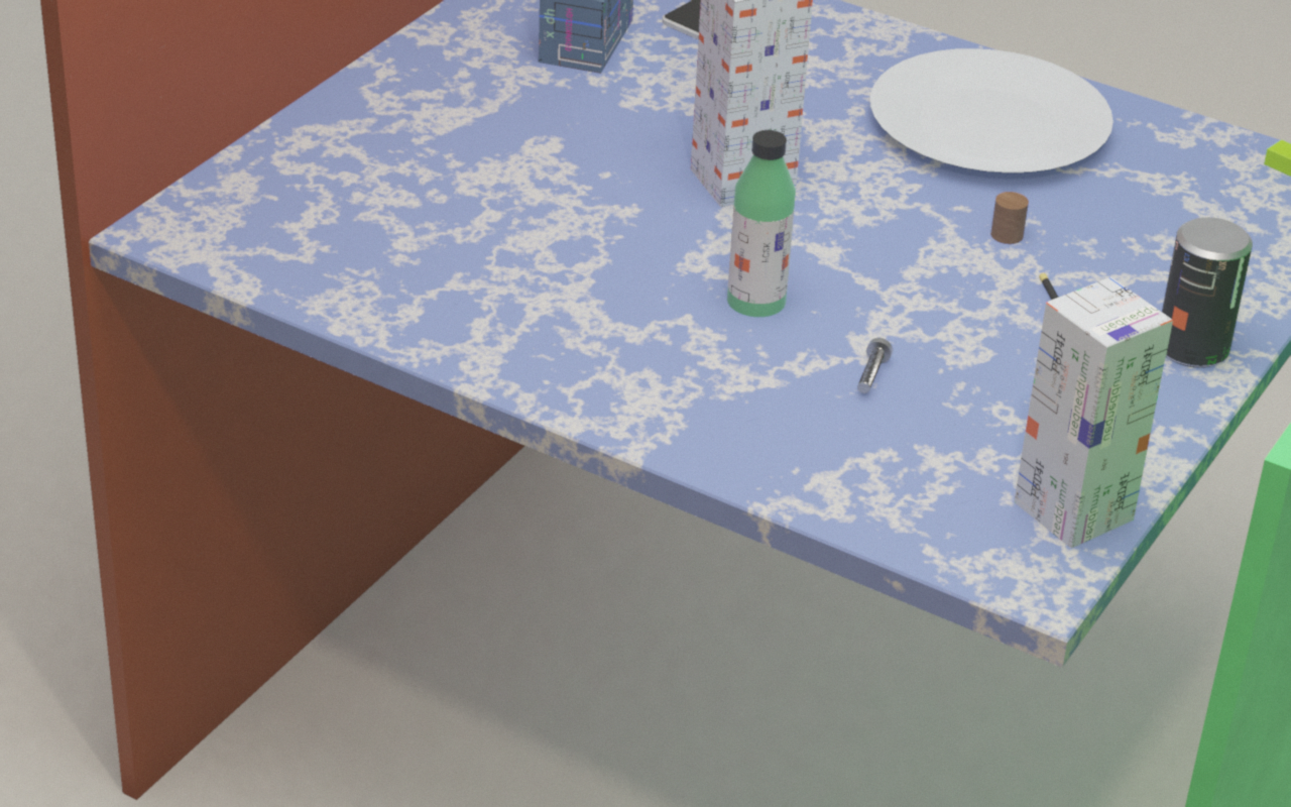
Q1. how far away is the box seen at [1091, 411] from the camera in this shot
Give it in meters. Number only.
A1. 2.08

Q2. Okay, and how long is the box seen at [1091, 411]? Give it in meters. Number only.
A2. 0.22

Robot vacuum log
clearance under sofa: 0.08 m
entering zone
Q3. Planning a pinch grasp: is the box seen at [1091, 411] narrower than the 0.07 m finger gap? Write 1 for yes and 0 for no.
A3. 0

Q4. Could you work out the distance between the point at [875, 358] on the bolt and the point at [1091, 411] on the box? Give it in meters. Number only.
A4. 0.3

